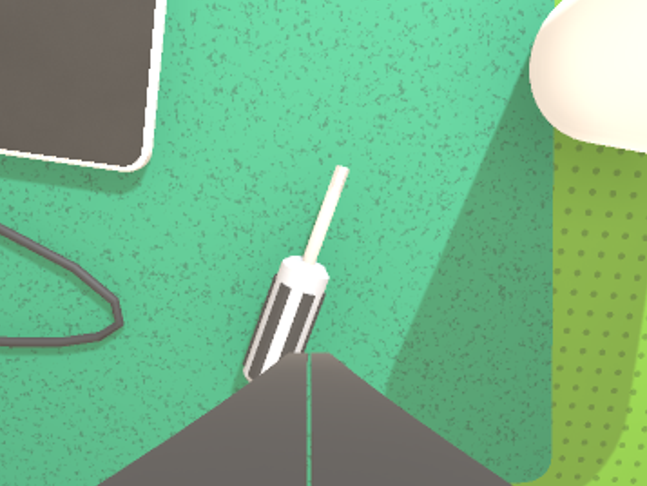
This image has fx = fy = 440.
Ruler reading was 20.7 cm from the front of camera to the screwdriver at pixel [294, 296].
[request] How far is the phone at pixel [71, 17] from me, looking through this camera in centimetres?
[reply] It's 19 cm away.
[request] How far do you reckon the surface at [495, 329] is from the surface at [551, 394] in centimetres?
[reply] Straight line: 5 cm.
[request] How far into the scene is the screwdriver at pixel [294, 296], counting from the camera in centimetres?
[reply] 20.7 cm.
